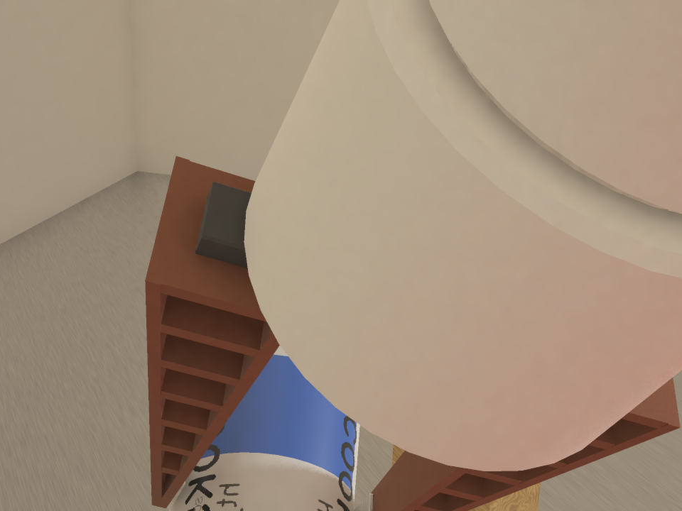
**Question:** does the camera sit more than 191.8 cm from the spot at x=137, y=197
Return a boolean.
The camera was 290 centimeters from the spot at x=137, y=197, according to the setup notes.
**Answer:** true

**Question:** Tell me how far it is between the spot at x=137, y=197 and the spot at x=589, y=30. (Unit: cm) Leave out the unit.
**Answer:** 288.2

